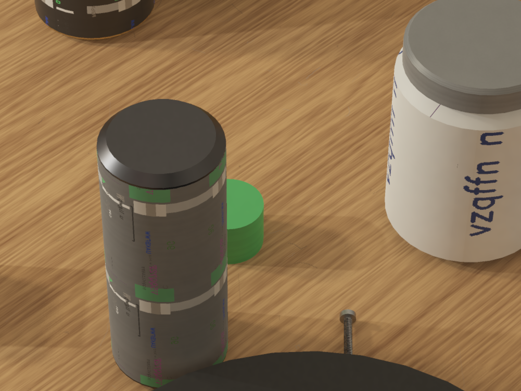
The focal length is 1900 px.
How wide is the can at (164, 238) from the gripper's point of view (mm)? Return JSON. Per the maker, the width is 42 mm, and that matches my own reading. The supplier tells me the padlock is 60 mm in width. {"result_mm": 42}
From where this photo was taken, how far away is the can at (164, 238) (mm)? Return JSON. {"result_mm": 633}
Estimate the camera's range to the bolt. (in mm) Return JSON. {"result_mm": 709}
